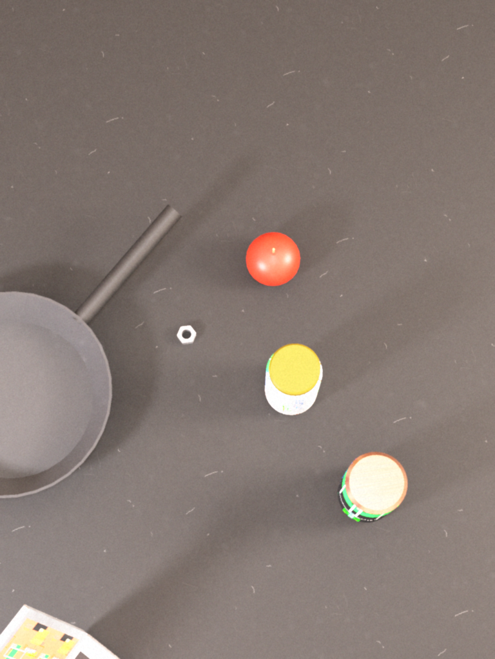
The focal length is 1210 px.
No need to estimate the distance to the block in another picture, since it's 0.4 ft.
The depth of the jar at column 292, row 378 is 4.3 ft.
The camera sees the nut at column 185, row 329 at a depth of 4.7 ft.
